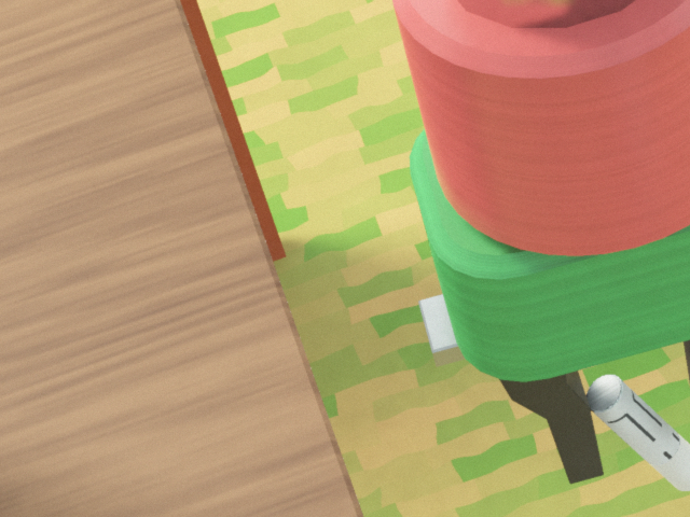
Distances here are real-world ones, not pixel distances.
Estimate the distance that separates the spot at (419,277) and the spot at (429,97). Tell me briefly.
Just about 51.6 inches.
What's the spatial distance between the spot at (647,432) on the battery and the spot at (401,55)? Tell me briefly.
My estimate is 53.4 inches.
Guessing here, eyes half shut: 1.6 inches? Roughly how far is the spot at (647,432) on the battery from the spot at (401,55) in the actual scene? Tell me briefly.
approx 53.4 inches
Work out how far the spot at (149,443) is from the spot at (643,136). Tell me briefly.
About 15.1 inches.
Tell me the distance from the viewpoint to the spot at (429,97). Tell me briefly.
It's roughly 18.7 inches from the lens.
